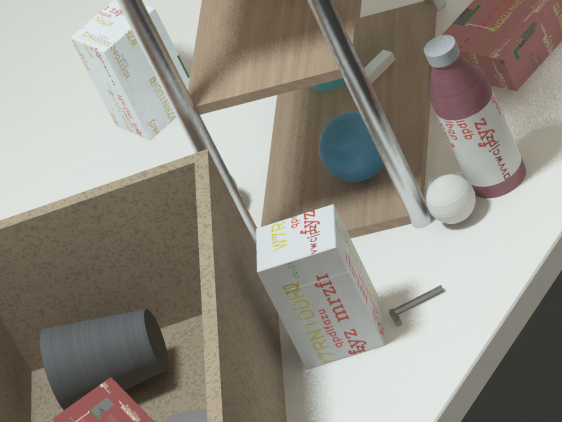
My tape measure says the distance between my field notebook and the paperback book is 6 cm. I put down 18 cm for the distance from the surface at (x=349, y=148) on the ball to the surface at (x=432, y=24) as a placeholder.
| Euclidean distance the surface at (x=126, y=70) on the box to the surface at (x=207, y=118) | 10 cm |
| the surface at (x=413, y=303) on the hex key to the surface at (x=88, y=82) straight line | 61 cm |
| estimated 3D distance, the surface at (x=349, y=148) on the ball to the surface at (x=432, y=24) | 25 cm |
